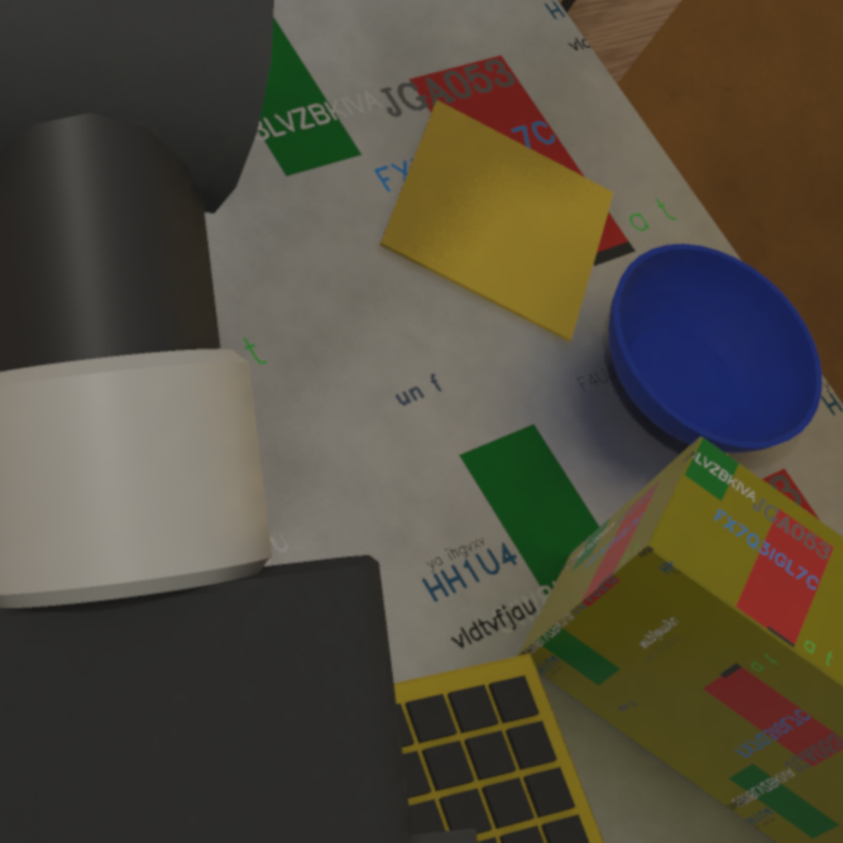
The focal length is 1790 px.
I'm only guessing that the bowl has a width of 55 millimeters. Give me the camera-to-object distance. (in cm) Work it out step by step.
Actual size ≈ 10.7 cm
Edges: (624, 272), (800, 432)
Size in pixels = √((800 - 624)² + (432 - 272)²) = 238 px
Depth = focal length · actual size / size in pixels = 1790 · 10.7 / 238 = 80.5 cm
